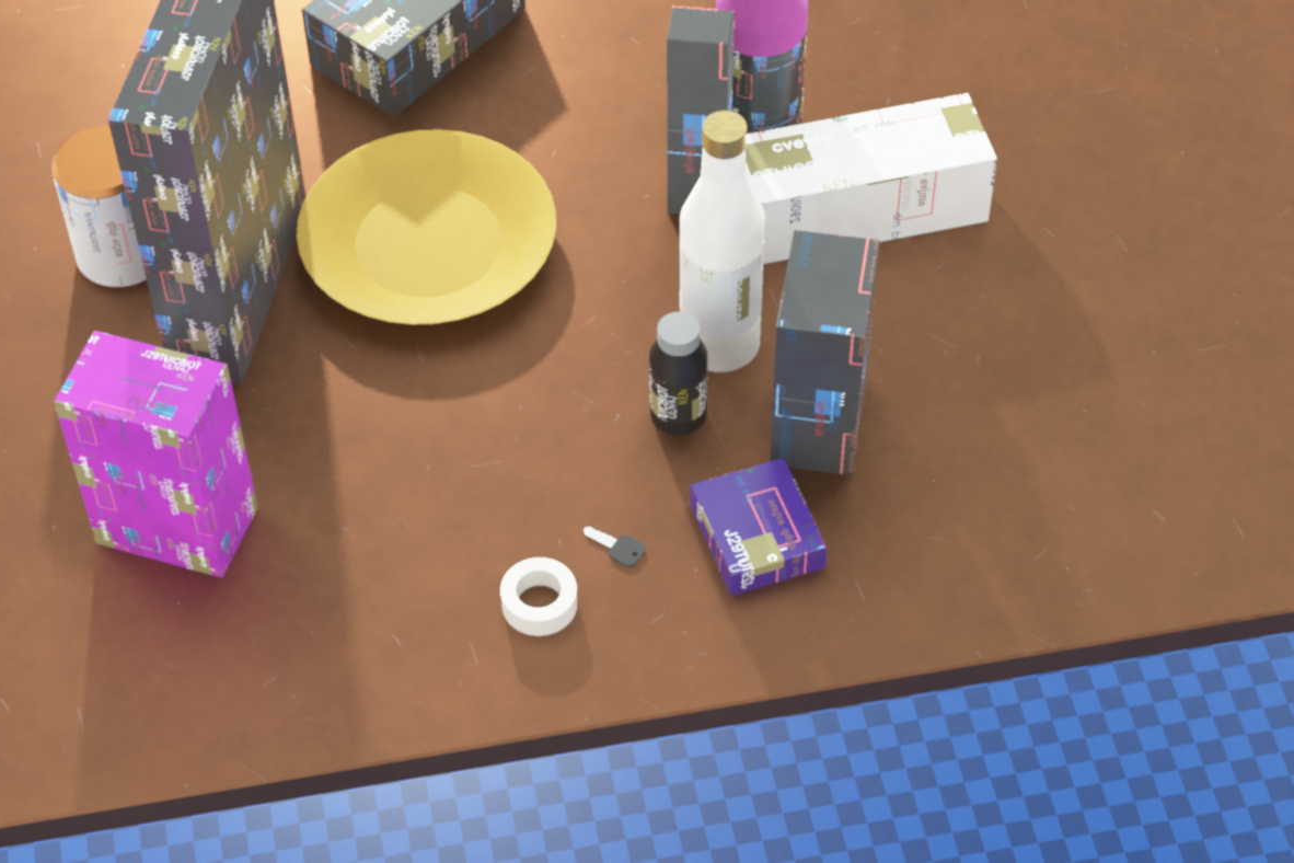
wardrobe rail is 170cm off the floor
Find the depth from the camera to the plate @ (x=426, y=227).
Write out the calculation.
Real size ≈ 20.0 cm
Edge pixels: (298, 227), (555, 227)
Size in the image = 555 - 298 = 257 px
Focal length ≈ 2650 px
Depth = focal length * real size / size in the image = 2650 * 20.0 / 257 = 206.2 cm
